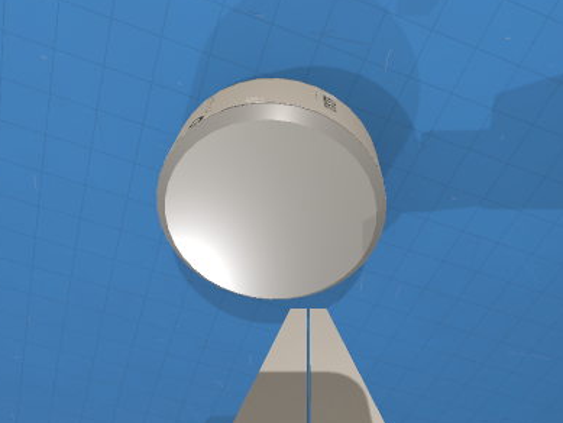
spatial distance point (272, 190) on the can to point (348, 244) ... 3.6 cm
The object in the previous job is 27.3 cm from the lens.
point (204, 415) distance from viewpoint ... 30.2 cm
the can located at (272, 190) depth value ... 17.8 cm
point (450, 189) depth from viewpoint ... 21.4 cm
